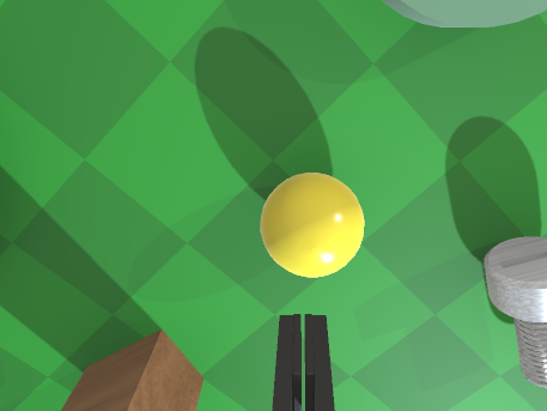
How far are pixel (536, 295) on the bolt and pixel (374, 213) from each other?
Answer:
7.3 cm
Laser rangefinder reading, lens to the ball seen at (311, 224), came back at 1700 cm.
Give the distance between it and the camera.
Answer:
That 1700 cm doesn't fit this picture. I'd estimate 14.9 cm.
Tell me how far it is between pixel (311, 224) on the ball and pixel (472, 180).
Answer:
8.5 cm
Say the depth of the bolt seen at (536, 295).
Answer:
16.2 cm
